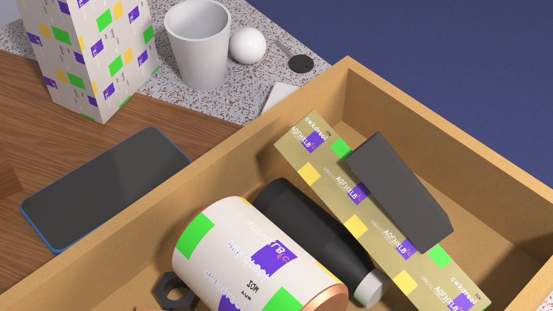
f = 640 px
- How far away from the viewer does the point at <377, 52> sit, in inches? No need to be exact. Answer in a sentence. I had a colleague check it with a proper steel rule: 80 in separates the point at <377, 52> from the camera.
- The stated value is 80 in.
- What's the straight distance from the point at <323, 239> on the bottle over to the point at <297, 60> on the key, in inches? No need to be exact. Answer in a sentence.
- I get 12 in.
